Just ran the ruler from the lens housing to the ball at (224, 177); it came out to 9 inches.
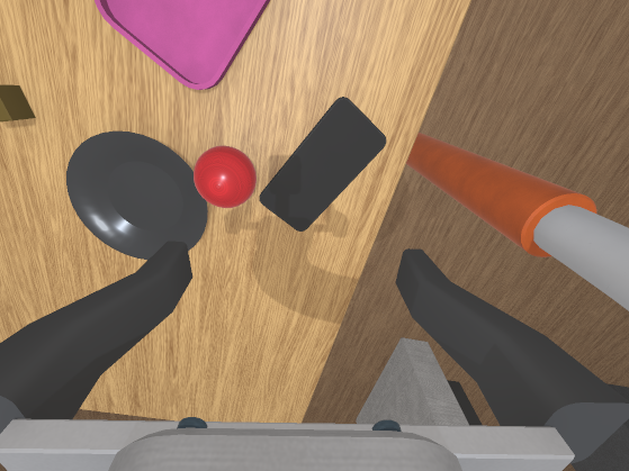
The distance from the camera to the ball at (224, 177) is 9 inches.
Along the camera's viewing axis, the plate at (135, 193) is 11 inches out.
